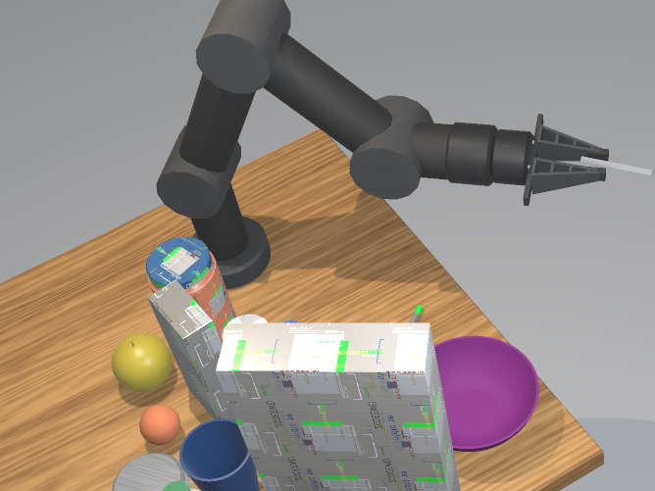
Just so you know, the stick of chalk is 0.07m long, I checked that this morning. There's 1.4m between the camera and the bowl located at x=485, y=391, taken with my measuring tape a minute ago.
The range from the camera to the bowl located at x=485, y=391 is 1.4m.
